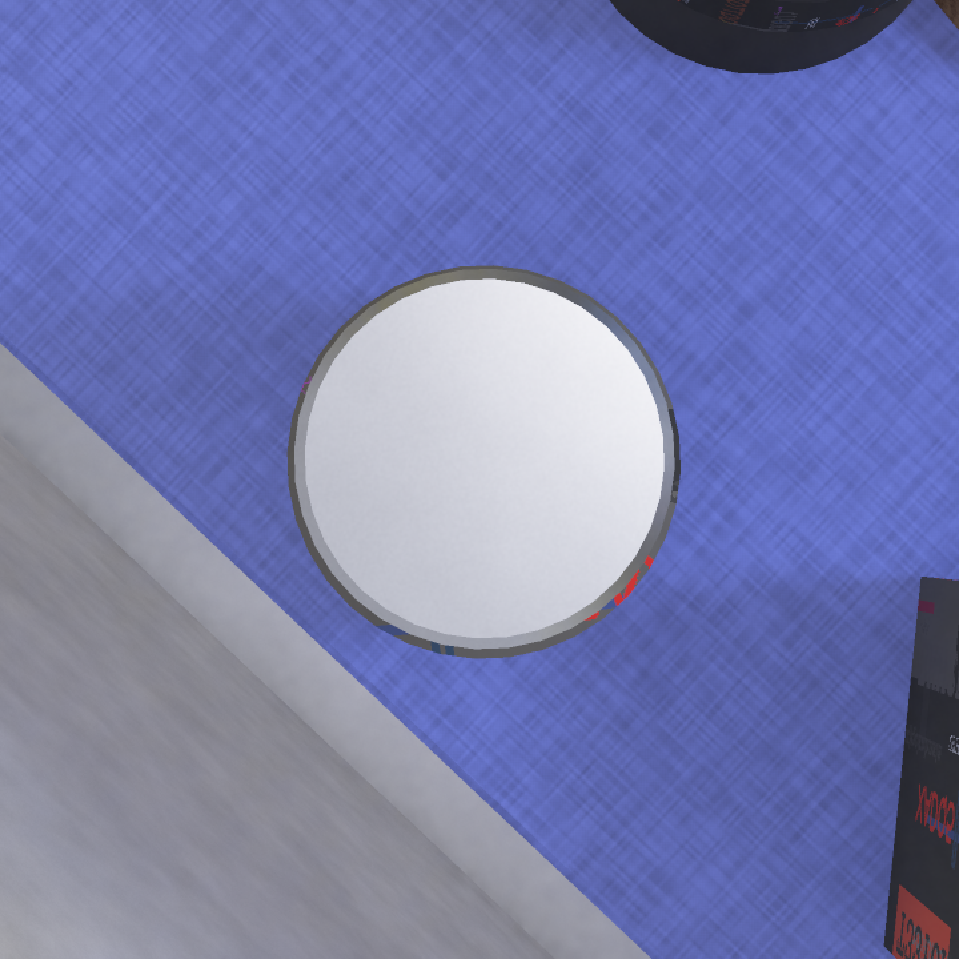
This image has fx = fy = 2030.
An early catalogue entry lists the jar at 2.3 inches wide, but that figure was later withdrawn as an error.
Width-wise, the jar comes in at 2.7 inches.
